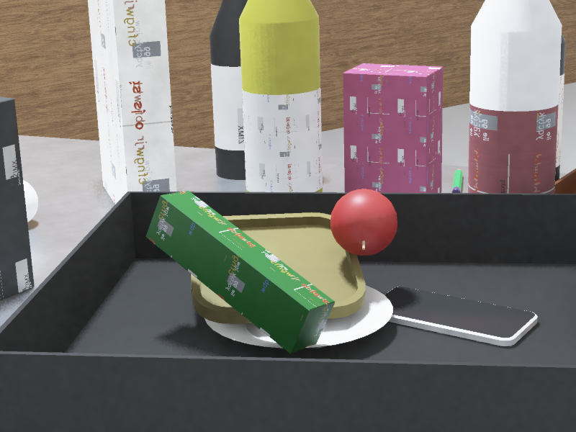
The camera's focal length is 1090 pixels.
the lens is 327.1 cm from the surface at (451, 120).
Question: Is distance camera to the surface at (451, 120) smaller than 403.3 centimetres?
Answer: yep

